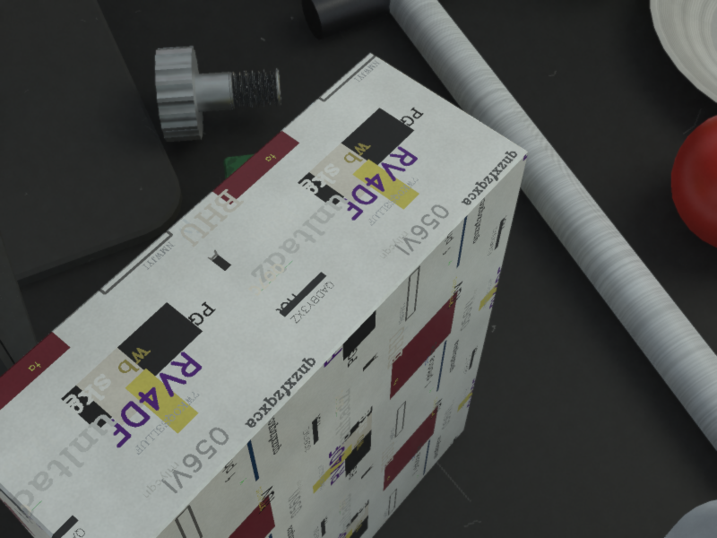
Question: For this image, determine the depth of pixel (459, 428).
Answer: 449 millimeters

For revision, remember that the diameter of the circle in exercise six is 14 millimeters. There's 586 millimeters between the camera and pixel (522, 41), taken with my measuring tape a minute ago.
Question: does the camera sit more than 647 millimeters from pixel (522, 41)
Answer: no

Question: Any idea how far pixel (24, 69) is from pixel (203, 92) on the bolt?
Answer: 111 millimeters

